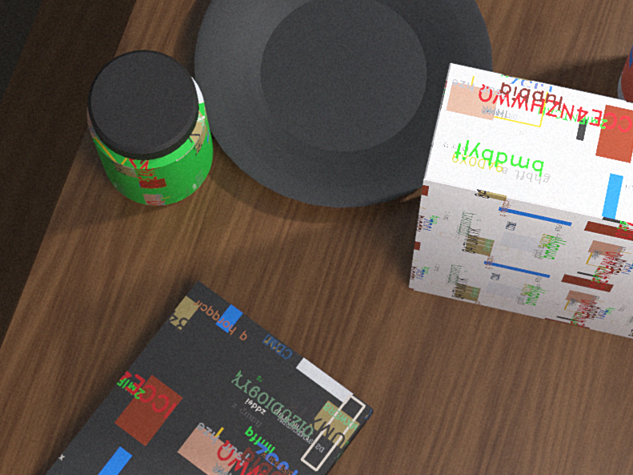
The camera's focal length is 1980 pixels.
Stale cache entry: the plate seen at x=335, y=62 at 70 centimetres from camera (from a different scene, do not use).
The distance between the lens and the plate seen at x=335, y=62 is 111.6 centimetres.
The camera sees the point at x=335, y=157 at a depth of 110 centimetres.
